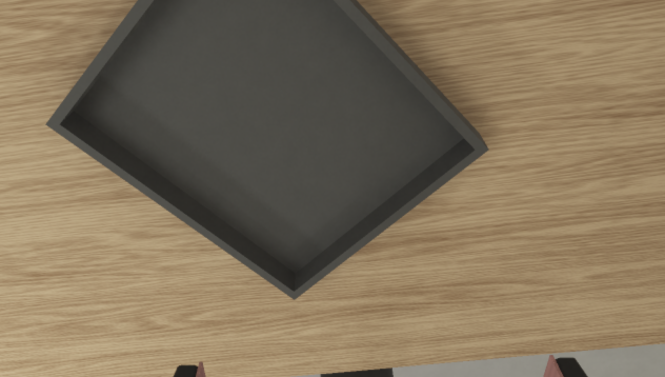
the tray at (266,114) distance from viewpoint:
35.1 cm
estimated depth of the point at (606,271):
43 cm
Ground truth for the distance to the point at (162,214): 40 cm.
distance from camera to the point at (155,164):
37.4 cm
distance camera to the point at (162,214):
40 cm
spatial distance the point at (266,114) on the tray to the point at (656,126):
27.2 cm
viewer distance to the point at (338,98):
35 cm
